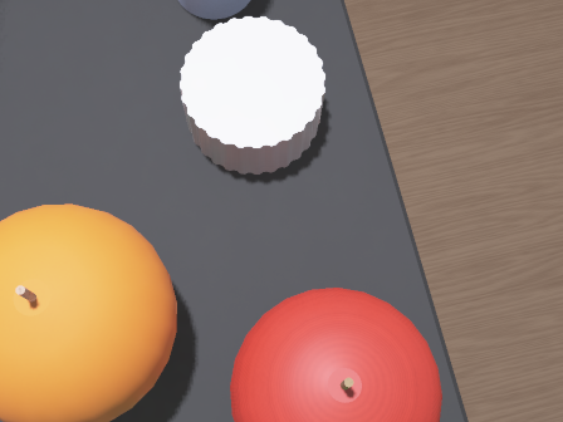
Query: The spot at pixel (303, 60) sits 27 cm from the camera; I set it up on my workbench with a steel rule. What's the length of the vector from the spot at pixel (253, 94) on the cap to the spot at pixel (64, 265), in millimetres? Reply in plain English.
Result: 97mm
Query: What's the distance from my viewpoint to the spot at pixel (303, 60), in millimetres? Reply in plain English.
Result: The answer is 270mm.
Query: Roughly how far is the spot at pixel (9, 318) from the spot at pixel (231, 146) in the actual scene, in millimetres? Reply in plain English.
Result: I get 100mm.
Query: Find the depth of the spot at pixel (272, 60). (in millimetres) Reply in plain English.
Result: 270mm from the camera.
